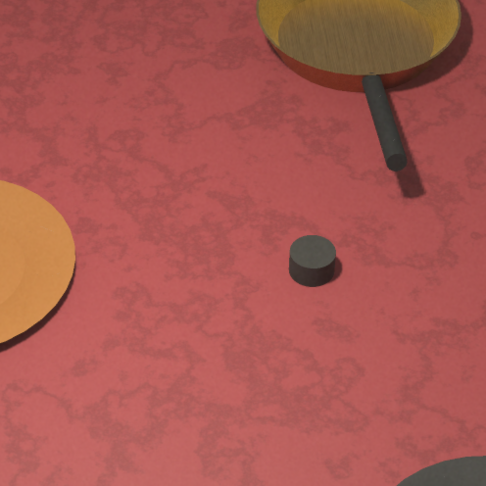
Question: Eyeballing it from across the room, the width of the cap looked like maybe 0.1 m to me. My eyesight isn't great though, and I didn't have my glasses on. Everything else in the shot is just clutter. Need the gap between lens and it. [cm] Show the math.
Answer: Real size ≈ 4.5 cm
Endpoints: (289, 261), (334, 261)
Size in pixels = 334 − 289 = 45 px
Focal length ≈ 1460 px
Depth = focal length × real size ÷ size in pixels = 1460 × 4.5 ÷ 45 = 146.0 cm
